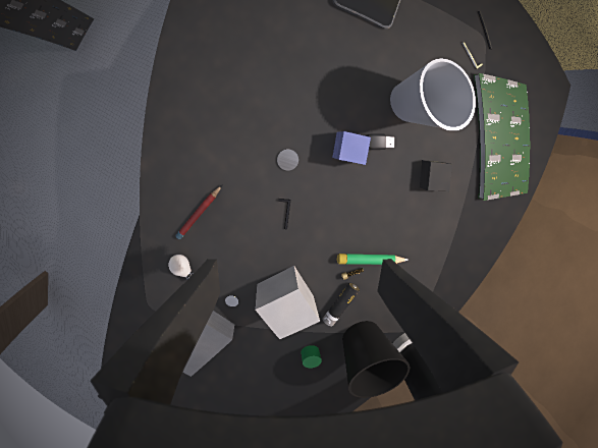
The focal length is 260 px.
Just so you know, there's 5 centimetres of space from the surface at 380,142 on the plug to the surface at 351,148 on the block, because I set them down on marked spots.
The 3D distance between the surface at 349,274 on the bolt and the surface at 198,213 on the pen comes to 22 centimetres.
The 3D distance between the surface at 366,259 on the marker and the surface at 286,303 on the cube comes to 12 centimetres.
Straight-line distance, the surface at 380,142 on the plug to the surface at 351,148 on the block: 5 centimetres.
